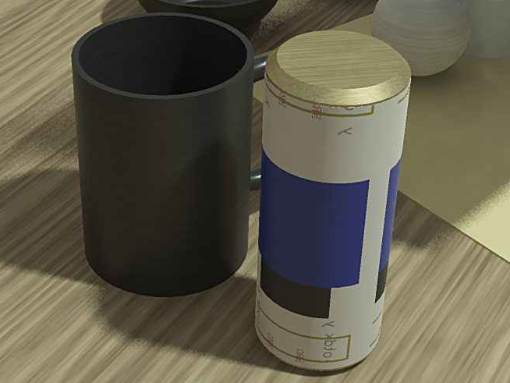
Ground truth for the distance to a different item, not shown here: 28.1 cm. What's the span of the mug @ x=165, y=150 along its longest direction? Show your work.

Distance ≈ 49.7 cm
Opposite edges: (170, 12), (170, 296)
Span in the image = 296 − 12 = 284 px
Focal length ≈ 1100 px
Physical span = distance × span in the image / focal length = 49.7 × 284 / 1100 = 12.8 cm
